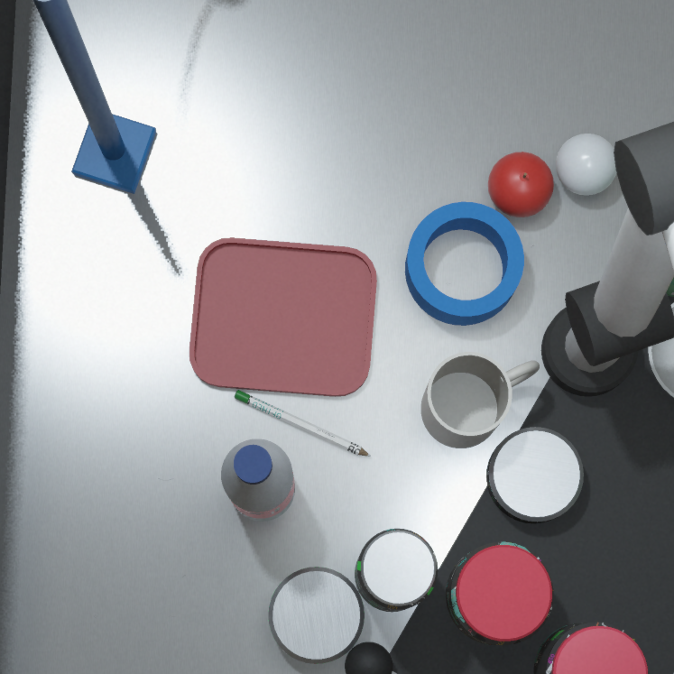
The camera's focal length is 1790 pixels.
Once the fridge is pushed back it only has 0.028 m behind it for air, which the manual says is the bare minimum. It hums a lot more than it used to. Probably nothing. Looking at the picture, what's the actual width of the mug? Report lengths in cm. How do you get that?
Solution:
Depth ≈ 160.5 cm
Endpoints: (438, 366), (505, 414)
Apparent size = √((505 − 438)² + (414 − 366)²) = 82 px
Actual size = depth × apparent size / focal length = 160.5 × 82 / 1790 = 7.4 cm
